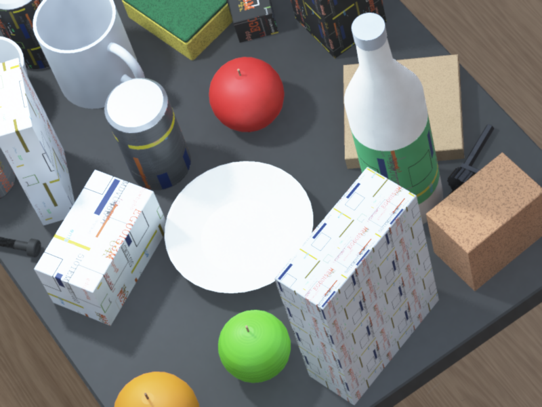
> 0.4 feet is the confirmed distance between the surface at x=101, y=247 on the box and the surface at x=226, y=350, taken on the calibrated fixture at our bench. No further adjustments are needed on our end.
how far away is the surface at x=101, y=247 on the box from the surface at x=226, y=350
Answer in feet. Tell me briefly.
Straight line: 0.4 feet.
